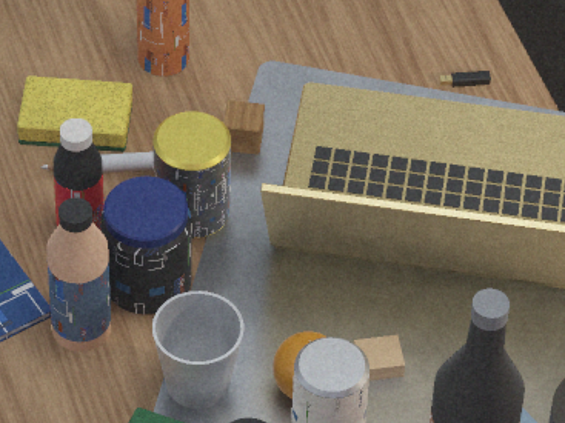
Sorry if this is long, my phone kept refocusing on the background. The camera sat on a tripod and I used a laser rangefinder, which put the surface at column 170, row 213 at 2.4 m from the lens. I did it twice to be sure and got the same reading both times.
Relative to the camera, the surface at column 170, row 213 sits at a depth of 2.4 m.
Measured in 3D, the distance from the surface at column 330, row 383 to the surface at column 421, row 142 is 0.4 m.
